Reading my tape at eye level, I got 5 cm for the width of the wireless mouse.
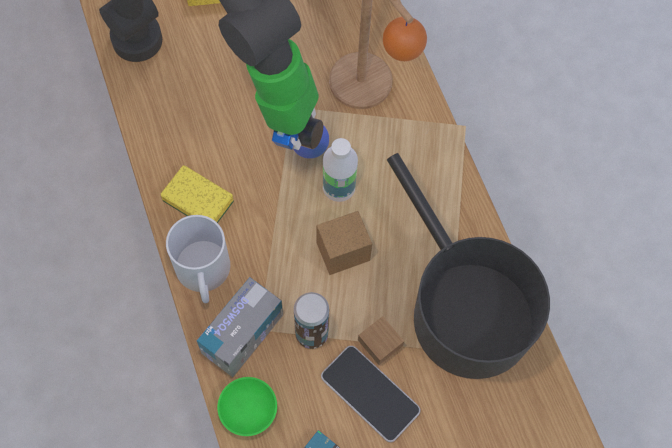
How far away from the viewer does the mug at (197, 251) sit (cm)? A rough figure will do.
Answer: Roughly 165 cm from the viewpoint.
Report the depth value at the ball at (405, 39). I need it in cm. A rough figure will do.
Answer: It's 146 cm away.
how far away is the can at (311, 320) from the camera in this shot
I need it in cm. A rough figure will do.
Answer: Approximately 147 cm.
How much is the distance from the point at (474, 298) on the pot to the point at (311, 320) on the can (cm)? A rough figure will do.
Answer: Looks like 31 cm.
